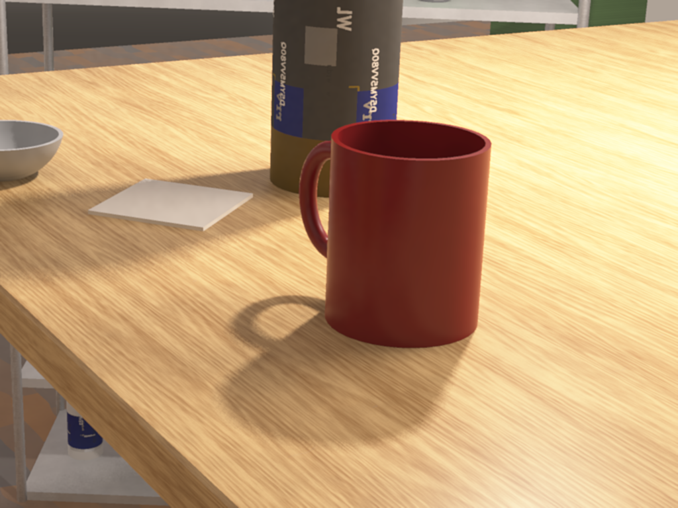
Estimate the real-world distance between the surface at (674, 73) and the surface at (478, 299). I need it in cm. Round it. Somewhere around 75 cm.
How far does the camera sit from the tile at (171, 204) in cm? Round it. Looks like 88 cm.
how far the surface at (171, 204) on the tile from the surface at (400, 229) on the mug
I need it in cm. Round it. Around 26 cm, point to point.
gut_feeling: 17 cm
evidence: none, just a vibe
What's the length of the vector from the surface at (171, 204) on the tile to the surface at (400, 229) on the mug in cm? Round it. About 26 cm, straight-line.
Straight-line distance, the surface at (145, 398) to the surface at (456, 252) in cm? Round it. Roughly 17 cm in a straight line.
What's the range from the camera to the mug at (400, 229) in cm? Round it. The camera is 66 cm from the mug at (400, 229).
